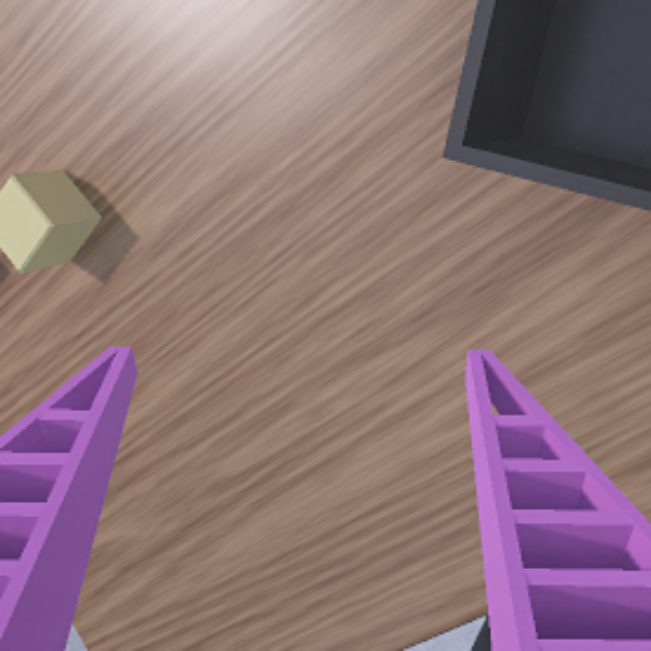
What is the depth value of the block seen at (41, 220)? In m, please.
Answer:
0.405
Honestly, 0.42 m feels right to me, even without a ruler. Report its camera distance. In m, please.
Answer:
0.405
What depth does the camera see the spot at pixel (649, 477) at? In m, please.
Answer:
0.333
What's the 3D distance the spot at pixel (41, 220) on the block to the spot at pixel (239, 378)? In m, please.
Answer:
0.13
